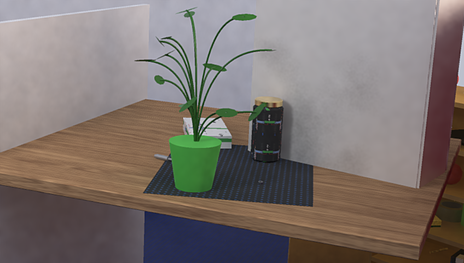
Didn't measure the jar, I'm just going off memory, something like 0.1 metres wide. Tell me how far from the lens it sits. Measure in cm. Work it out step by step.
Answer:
Actual span ~ 7.2 cm
Endpoints: (251, 128), (281, 130)
Span in the image = sqrt((281 - 251)**2 + (130 - 128)**2) = 30 px
Focal length ~ 780 px
Distance from the camera = focal length * actual span / span in the image = 780 * 7.2 / 30 = 187.2 cm
